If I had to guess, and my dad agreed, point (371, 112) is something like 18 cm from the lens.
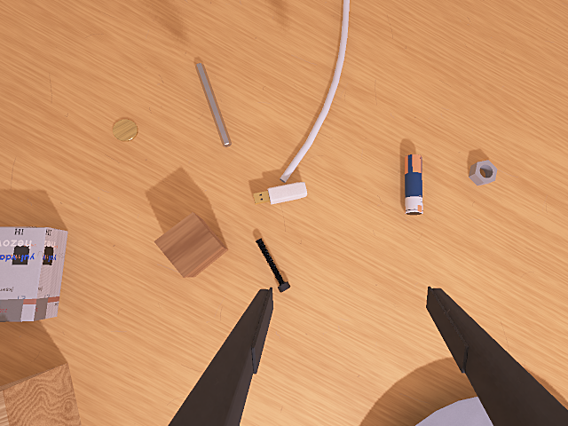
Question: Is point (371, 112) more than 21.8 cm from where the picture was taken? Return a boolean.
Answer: True

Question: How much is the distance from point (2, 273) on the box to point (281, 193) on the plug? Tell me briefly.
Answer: ~18.9 cm

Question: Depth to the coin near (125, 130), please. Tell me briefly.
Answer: 27.6 cm from the camera.

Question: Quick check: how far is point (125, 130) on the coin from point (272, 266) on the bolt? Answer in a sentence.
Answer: I'd say 16 cm.

